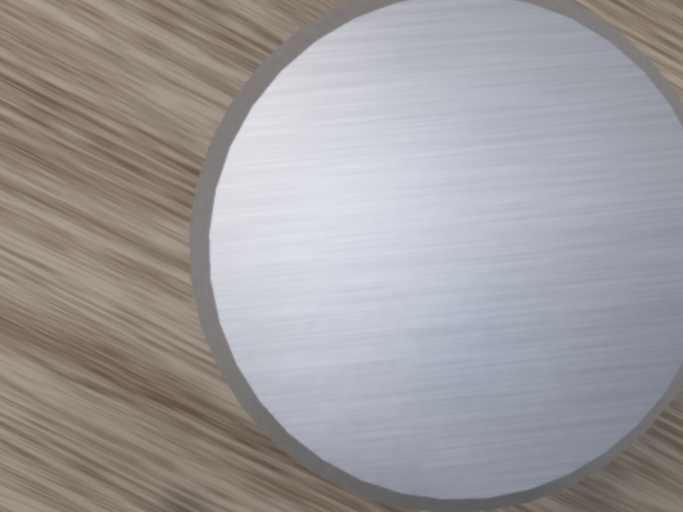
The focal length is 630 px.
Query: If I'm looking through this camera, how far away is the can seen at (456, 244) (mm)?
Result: 95 mm
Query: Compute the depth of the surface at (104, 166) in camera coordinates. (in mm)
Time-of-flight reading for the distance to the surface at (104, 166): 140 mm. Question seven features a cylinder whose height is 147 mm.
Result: 140 mm
